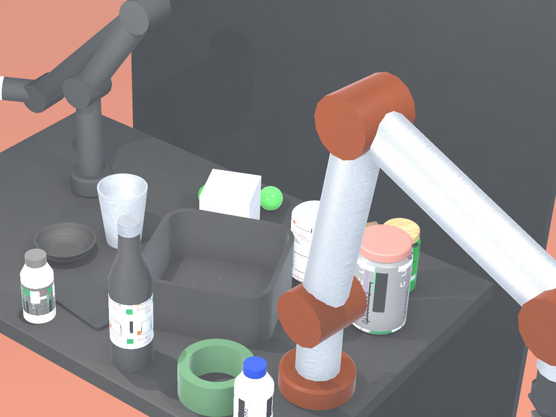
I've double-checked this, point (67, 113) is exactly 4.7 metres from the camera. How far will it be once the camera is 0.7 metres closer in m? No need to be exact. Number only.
4

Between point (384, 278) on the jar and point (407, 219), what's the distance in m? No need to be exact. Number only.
0.2

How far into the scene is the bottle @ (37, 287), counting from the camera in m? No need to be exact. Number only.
2.4

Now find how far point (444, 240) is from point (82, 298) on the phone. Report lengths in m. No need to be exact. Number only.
0.8

